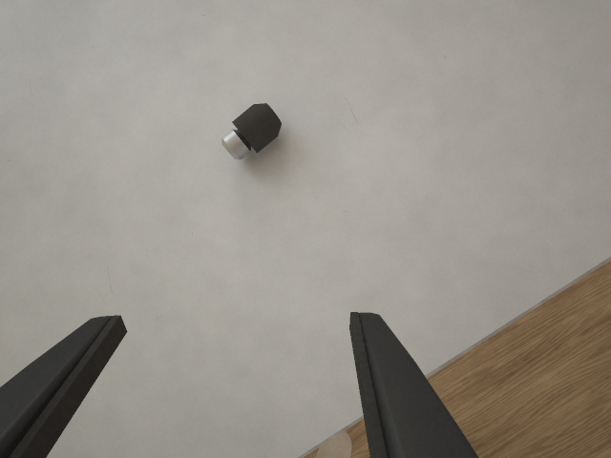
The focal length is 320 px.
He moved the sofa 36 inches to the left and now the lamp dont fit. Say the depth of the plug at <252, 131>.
Roughly 7.8 inches from the viewpoint.
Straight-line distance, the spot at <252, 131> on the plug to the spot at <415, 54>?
My estimate is 4.7 inches.
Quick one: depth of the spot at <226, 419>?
Approximately 7.3 inches.
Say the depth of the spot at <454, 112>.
7.8 inches, roughly.
